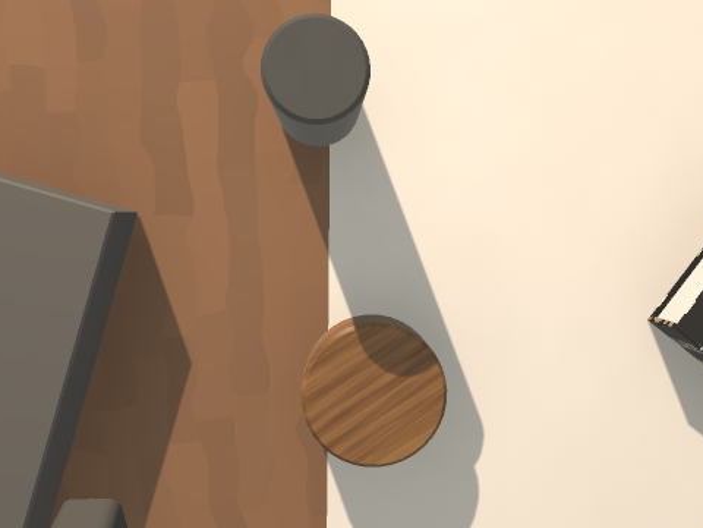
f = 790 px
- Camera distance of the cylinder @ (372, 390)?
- 9.8 inches
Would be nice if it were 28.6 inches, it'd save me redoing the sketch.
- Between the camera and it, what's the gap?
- 9.8 inches
